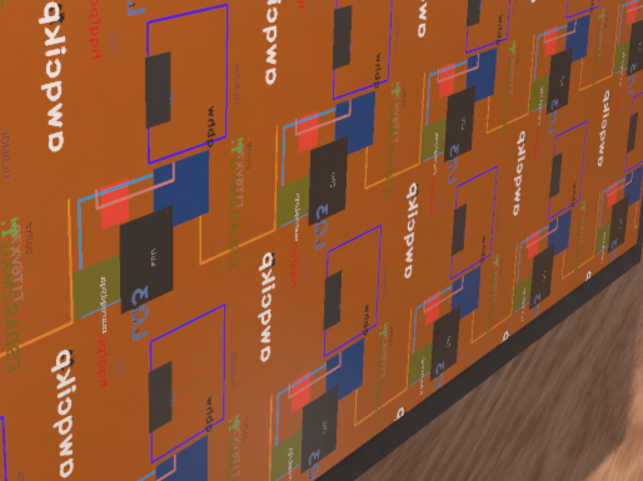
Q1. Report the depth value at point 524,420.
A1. 73.2 cm

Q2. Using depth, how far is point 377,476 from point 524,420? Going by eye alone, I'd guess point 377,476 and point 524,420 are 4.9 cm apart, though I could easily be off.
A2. 10.7 cm

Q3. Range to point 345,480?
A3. 39.1 cm

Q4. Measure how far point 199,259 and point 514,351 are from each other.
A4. 20.6 cm

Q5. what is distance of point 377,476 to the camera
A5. 66.8 cm

